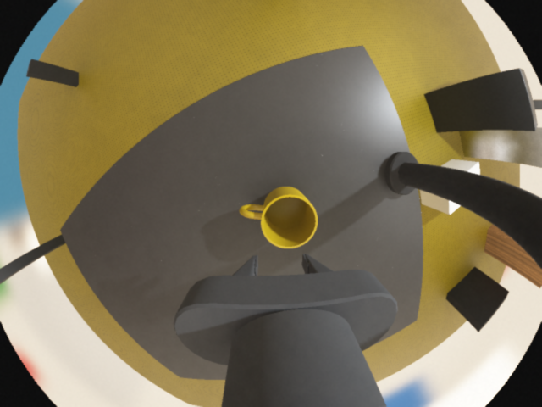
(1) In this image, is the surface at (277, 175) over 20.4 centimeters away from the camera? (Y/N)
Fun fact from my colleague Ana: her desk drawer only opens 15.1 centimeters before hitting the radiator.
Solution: Y
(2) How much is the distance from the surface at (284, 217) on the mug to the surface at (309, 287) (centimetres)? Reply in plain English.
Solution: About 25.9 centimeters, straight-line.
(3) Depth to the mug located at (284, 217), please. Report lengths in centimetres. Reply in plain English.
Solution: The mug located at (284, 217) sits about 33.5 centimeters away.
